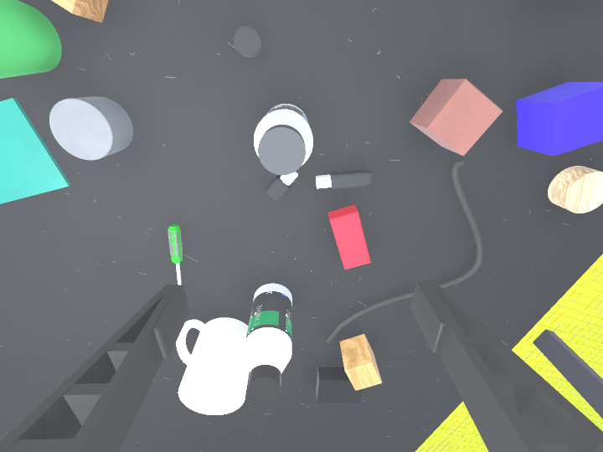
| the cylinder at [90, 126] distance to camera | 239 millimetres. |
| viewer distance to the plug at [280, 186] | 290 millimetres. |
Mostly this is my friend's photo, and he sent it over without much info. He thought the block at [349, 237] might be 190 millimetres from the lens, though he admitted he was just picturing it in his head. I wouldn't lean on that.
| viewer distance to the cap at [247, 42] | 234 millimetres. |
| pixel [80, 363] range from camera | 415 millimetres. |
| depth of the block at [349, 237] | 308 millimetres. |
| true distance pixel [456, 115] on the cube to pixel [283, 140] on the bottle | 152 millimetres. |
